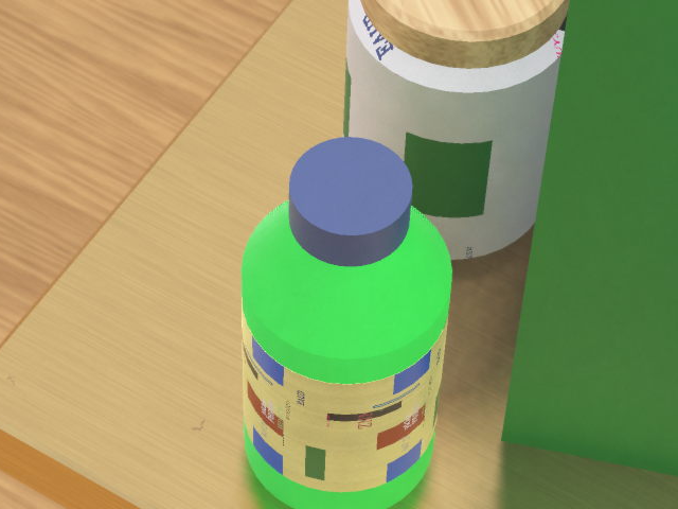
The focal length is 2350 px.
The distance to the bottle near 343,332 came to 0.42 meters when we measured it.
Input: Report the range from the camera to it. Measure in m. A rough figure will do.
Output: 0.42 meters
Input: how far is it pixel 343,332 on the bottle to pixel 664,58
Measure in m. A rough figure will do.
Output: 0.08 meters
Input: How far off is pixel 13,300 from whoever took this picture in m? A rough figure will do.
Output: 1.3 meters
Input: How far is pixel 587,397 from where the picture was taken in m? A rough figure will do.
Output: 0.46 meters
